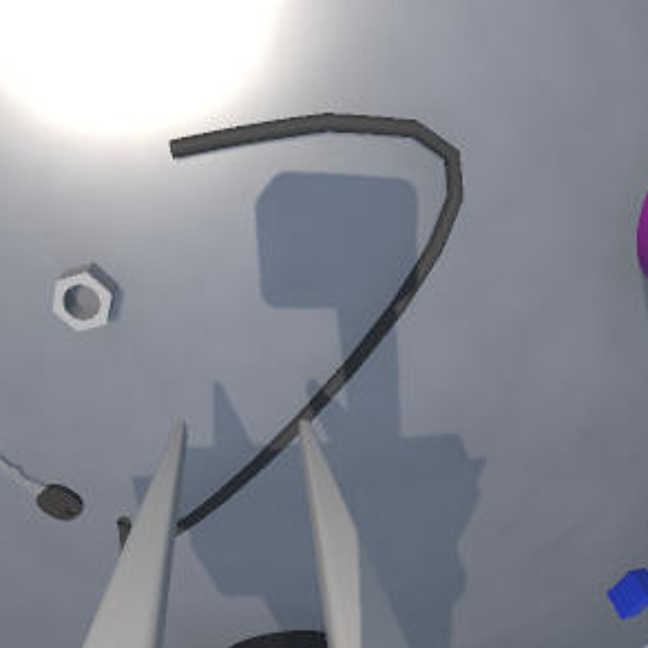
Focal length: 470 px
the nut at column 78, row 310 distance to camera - 121 millimetres.
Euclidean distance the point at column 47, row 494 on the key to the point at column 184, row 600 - 97 millimetres.
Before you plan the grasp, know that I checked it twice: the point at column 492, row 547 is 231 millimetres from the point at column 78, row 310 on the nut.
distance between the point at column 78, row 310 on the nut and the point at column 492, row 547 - 231 millimetres.
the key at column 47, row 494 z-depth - 150 millimetres.
